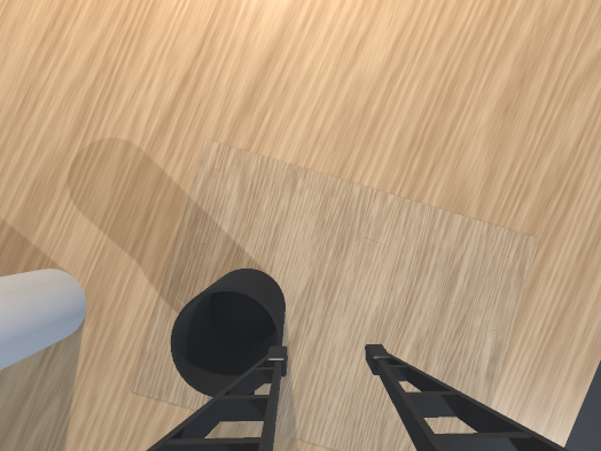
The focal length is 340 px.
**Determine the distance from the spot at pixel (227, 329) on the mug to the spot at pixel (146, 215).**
Roughly 6 inches.

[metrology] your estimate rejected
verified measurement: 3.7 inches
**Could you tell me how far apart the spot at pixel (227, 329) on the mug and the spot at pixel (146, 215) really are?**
3.7 inches.

